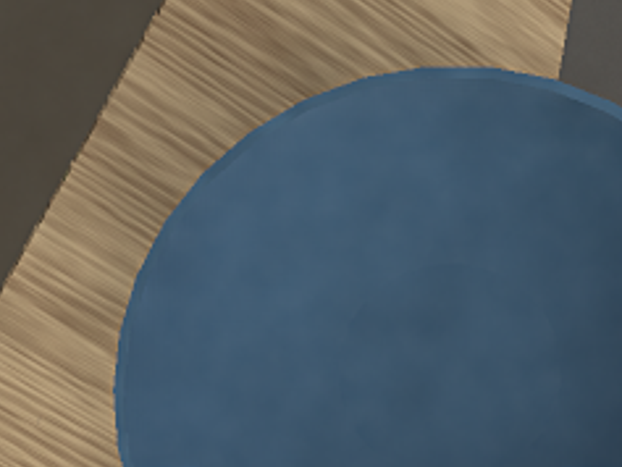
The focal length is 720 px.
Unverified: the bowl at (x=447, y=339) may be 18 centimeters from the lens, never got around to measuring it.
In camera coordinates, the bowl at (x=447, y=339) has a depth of 25.1 centimeters.
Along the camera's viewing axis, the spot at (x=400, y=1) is 25.1 centimeters out.
